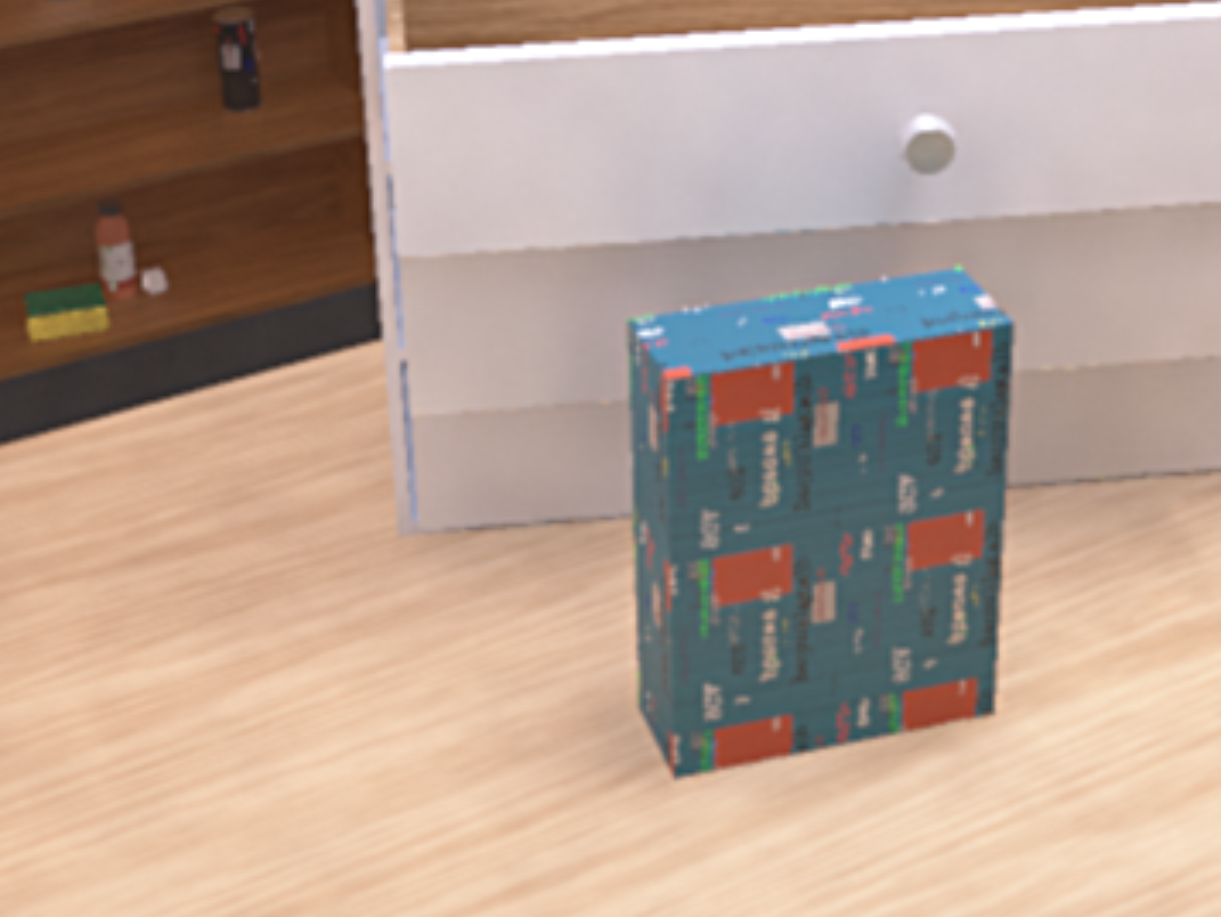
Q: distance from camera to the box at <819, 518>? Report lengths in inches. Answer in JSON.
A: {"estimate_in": 44.7}
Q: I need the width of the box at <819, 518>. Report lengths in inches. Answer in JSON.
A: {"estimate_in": 6.9}
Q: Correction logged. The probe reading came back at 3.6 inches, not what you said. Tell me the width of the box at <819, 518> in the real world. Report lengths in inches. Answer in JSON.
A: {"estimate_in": 3.6}
